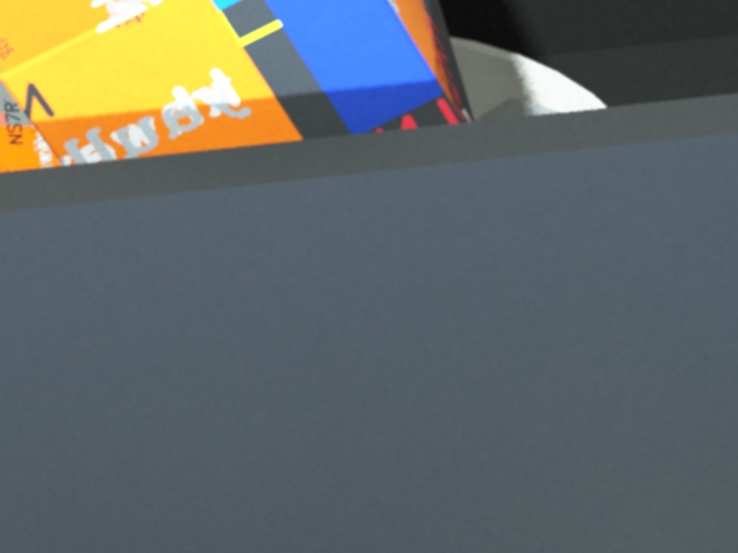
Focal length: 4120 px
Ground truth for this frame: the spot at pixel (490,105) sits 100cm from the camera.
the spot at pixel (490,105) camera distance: 100cm.
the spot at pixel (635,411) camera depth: 80.7cm.
